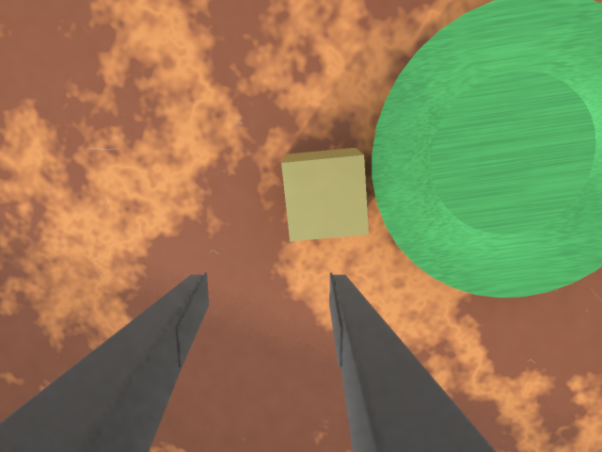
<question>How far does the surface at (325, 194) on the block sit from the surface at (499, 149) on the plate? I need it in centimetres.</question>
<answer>Roughly 10.8 cm in a straight line.</answer>
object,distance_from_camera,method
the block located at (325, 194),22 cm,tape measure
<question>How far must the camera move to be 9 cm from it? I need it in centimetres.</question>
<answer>It works out to 13 cm.</answer>
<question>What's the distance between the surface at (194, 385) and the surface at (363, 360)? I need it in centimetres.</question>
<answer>Straight line: 24.1 cm.</answer>
